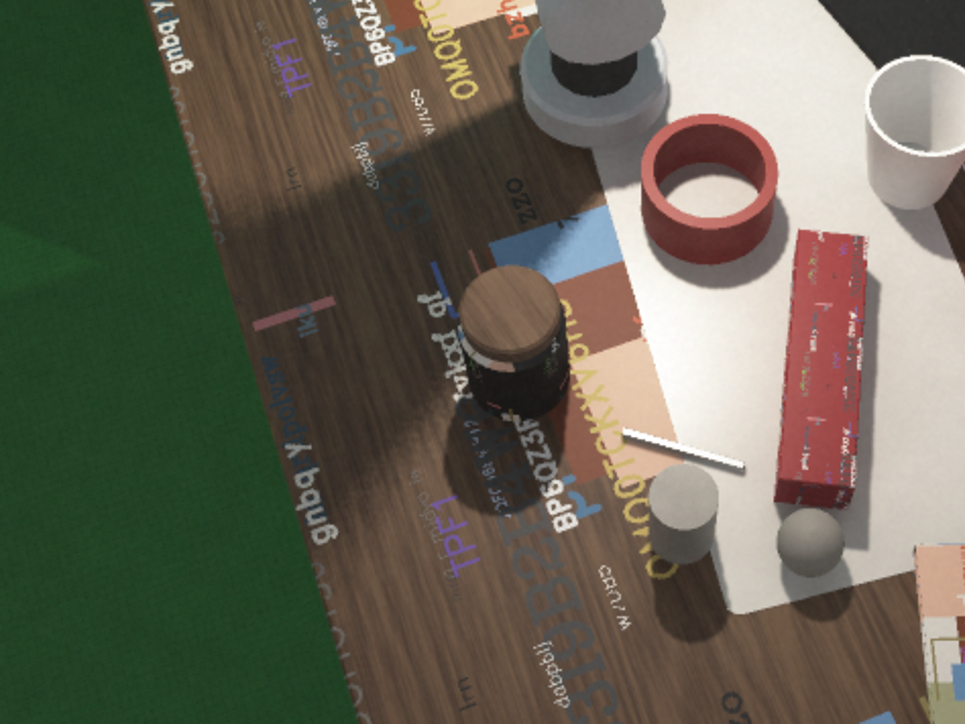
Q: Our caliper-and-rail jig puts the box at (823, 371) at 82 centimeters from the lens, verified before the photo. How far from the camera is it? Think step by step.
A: Depth: about 82.0 cm (your figure)
No estimate is needed, so the answer is 82.0 cm.
